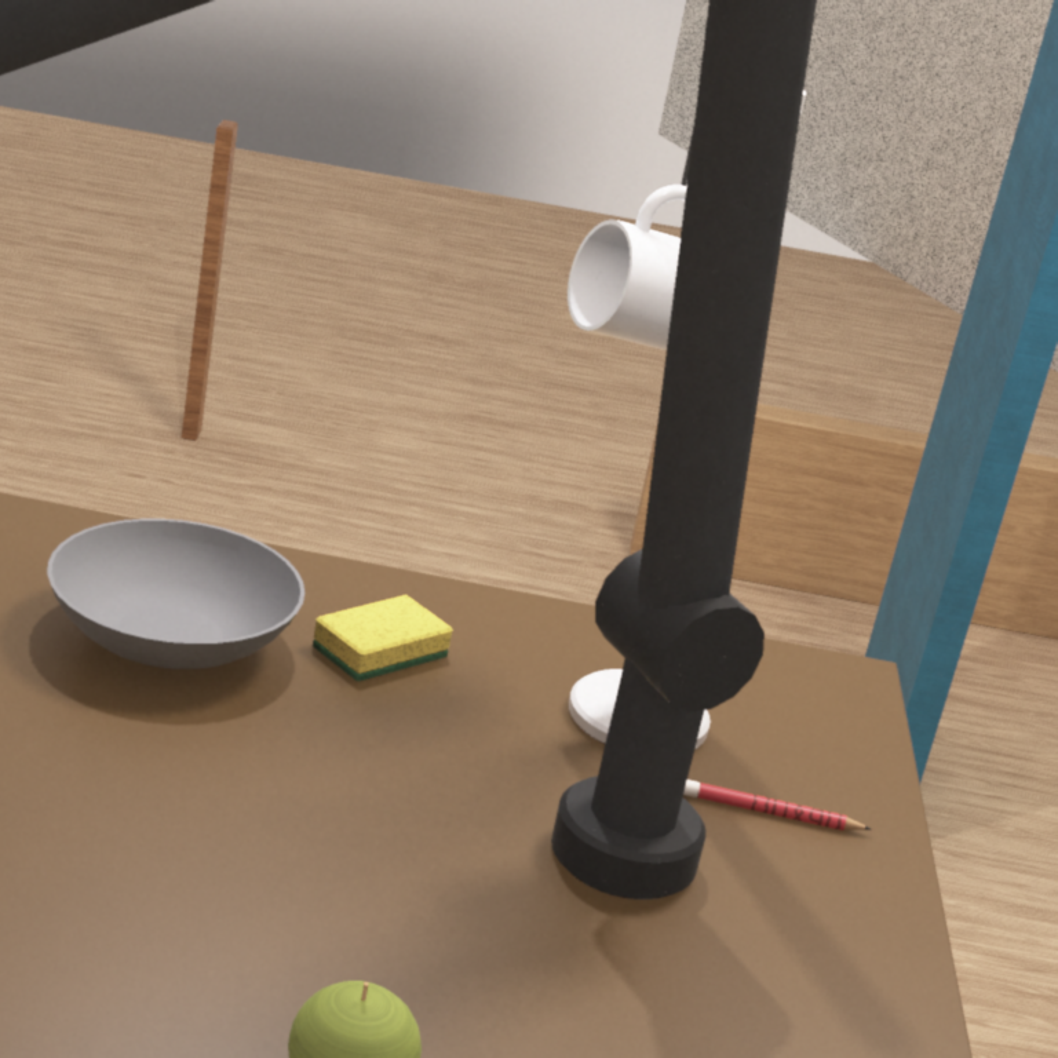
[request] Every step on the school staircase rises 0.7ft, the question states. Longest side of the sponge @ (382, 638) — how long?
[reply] About 0.3ft.
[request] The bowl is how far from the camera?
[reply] About 5.1ft.
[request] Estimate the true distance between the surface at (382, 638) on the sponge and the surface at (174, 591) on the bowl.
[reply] About 0.5ft.
